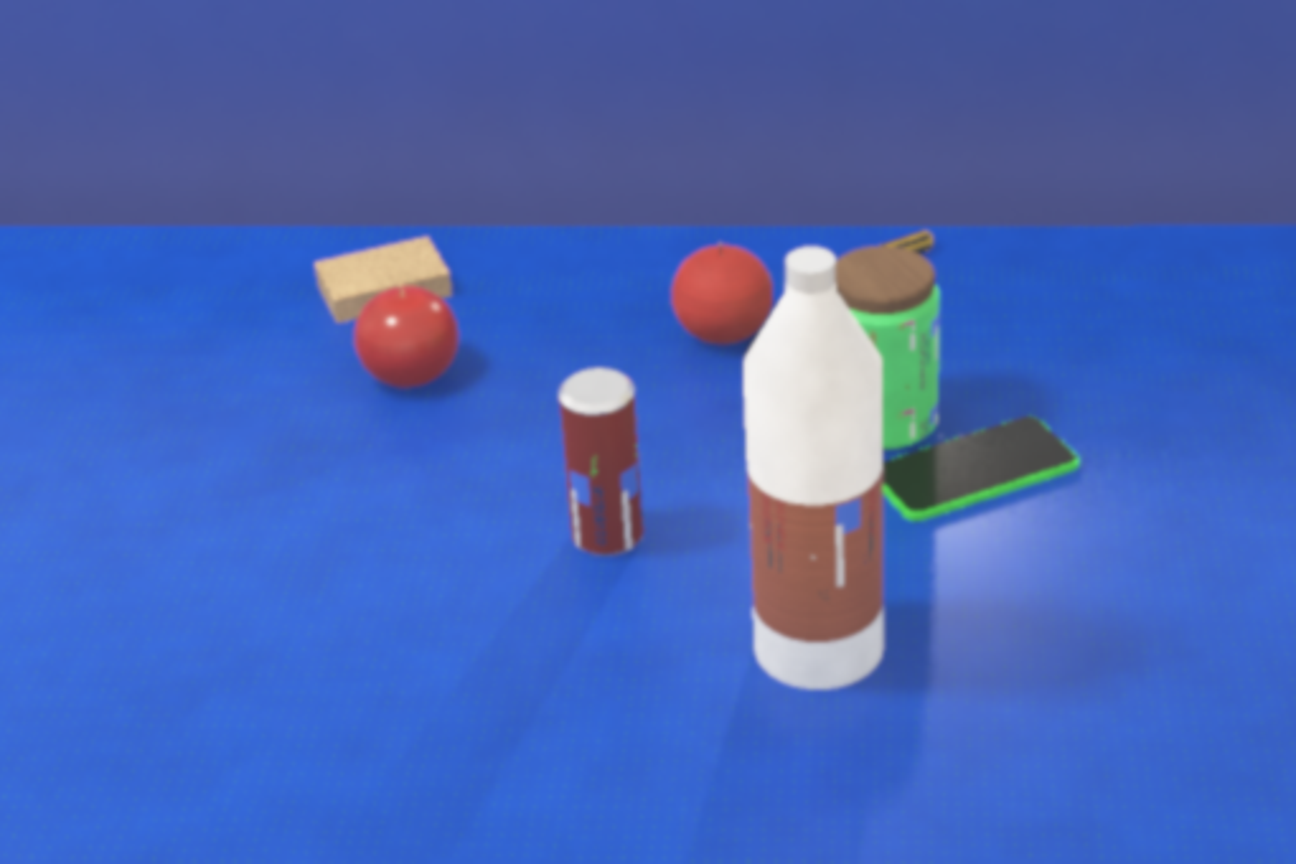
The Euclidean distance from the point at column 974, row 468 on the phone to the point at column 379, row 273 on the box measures 0.56 m.
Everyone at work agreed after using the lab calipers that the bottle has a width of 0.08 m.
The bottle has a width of 0.08 m.
